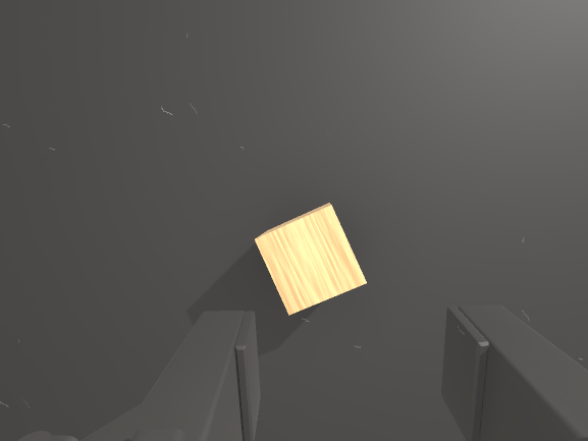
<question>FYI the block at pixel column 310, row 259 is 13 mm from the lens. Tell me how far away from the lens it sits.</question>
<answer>About 12.8 centimeters, going by the photo. Is 13 mm a typo?</answer>
